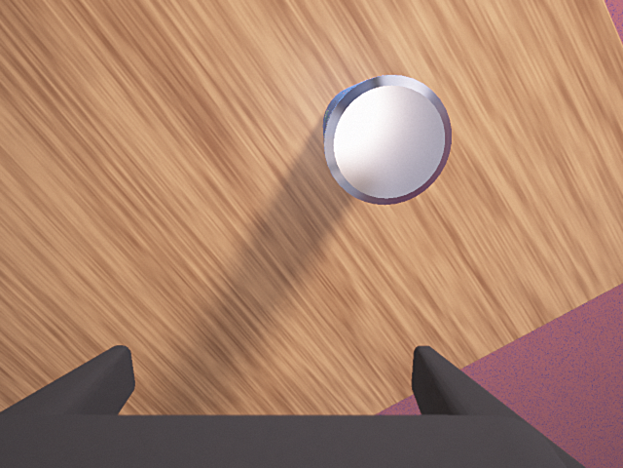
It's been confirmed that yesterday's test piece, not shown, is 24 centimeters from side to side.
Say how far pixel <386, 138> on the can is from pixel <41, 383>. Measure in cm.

Roughly 39.8 centimeters.

